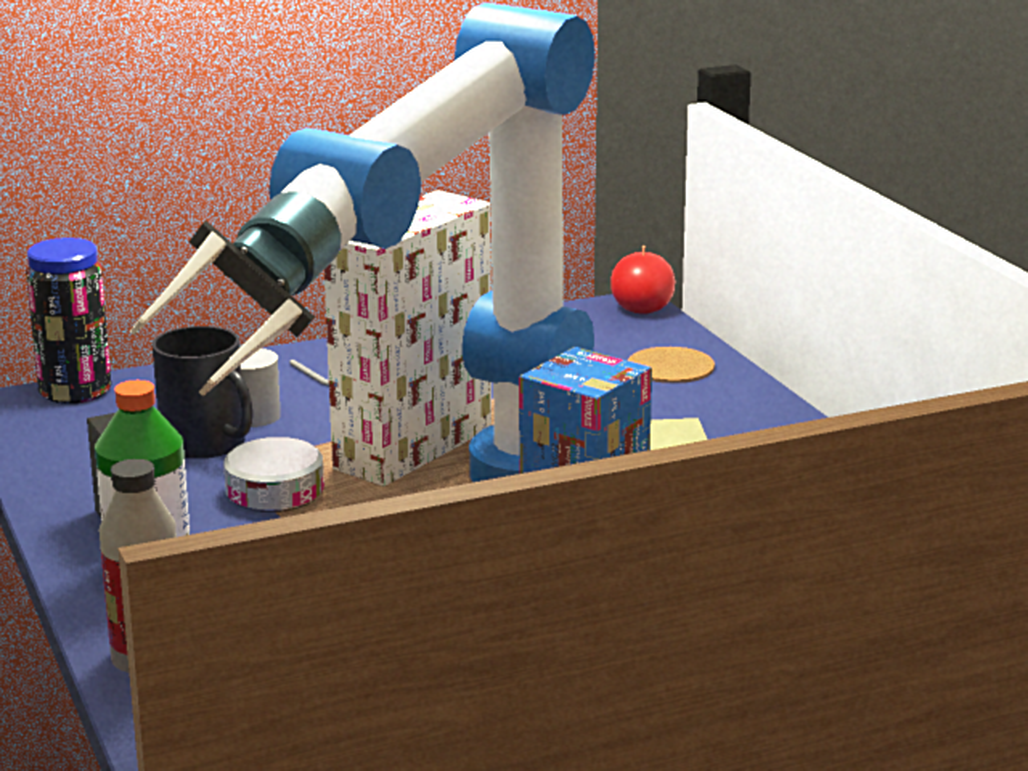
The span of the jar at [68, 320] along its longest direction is 0.16 m.
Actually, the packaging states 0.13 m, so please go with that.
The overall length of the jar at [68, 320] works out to 0.13 m.
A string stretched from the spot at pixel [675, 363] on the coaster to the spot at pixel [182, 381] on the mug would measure 0.42 m.
